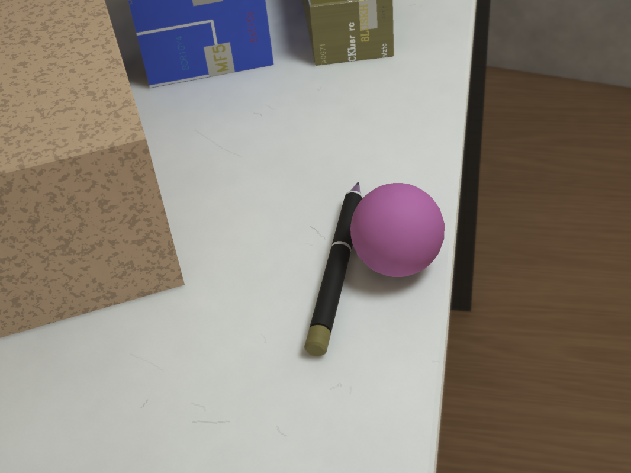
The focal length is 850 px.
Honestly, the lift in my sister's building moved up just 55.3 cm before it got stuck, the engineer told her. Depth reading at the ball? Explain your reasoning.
Physical size ≈ 3.9 cm
Edge pixels: (350, 229), (444, 229)
Apparent size = 444 − 350 = 94 px
Distance = focal length × physical size / apparent size = 850 × 3.9 / 94 = 35.3 cm
